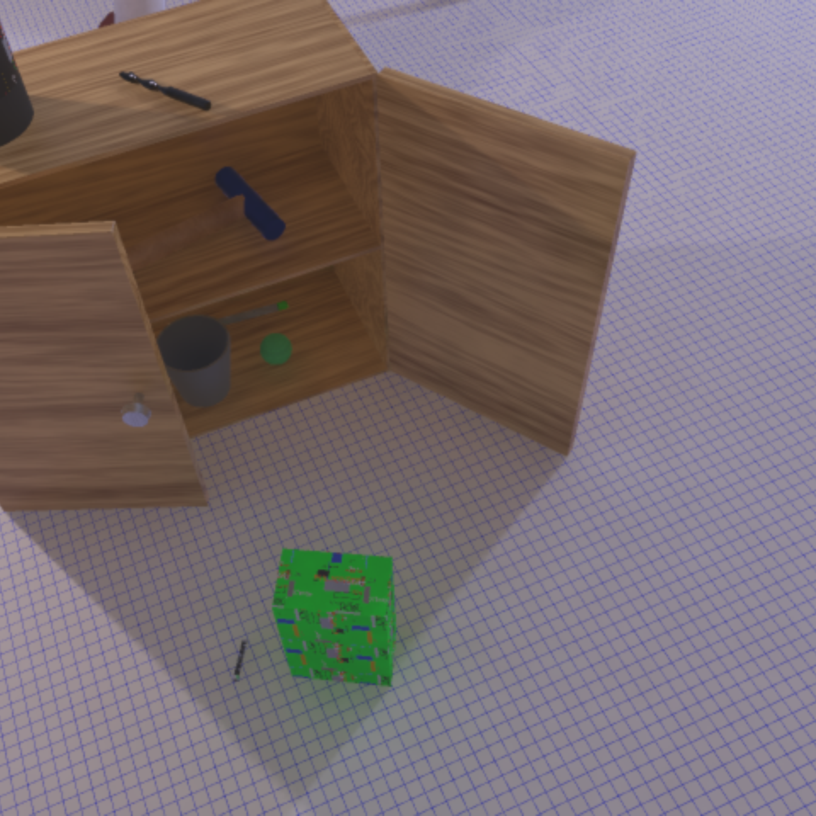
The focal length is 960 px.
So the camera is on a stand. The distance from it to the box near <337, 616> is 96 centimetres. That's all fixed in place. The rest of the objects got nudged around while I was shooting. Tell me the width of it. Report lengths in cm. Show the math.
Depth ≈ 96.0 cm, as given
Edges: (273, 612), (395, 622)
Size in the image = √((395 − 273)² + (622 − 612)²) = 122 px
Actual size = depth × size in the image ÷ focal length = 96.0 × 122 ÷ 960 = 12.2 cm
